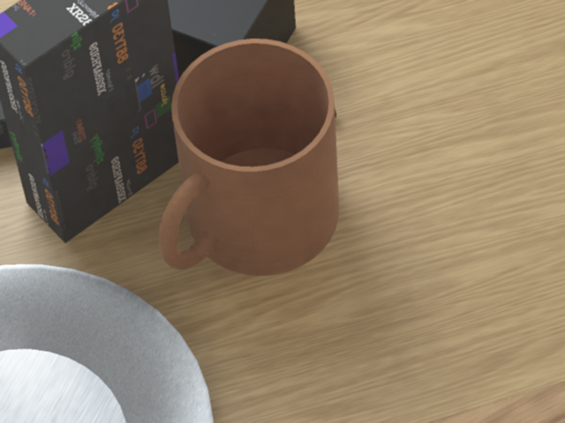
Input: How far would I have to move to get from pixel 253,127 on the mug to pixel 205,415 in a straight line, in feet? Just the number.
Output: 0.6
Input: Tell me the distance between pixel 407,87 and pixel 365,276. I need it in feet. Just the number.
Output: 0.4
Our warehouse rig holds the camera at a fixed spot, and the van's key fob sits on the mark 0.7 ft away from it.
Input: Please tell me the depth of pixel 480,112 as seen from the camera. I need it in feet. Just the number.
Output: 4.4
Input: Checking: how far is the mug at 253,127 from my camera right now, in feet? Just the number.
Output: 4.3
